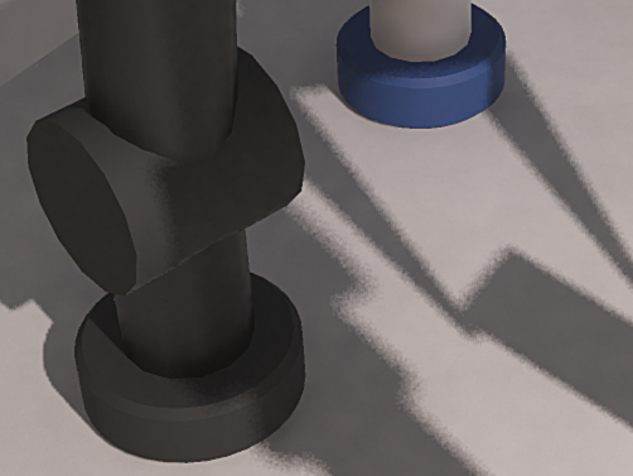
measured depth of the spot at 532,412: 76.5 cm.
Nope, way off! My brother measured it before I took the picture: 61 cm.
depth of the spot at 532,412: 61 cm.
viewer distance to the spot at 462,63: 74 cm.
